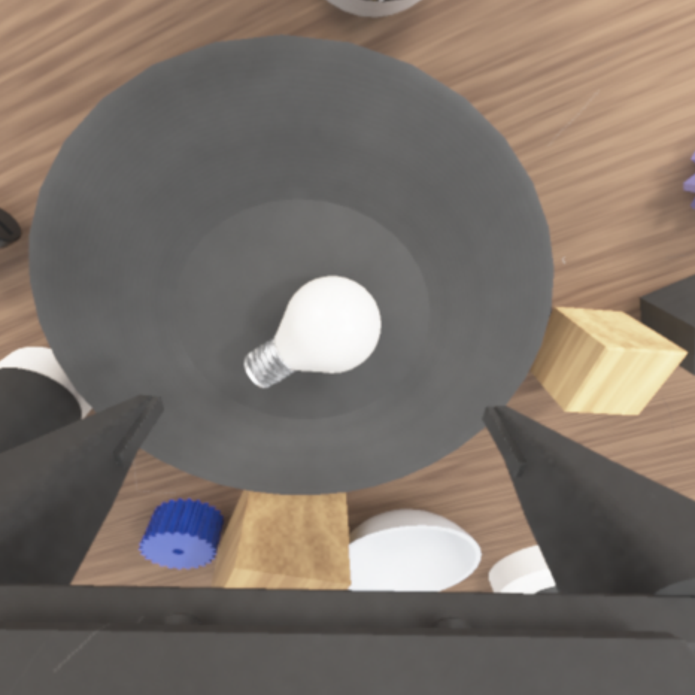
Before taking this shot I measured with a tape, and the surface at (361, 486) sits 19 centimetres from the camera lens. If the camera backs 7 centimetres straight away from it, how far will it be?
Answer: 26 centimetres.
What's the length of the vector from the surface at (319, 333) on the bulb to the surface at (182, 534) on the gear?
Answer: 18 centimetres.
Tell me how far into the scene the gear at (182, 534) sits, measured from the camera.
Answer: 21 centimetres.
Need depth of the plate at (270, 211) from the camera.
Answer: 12 centimetres.
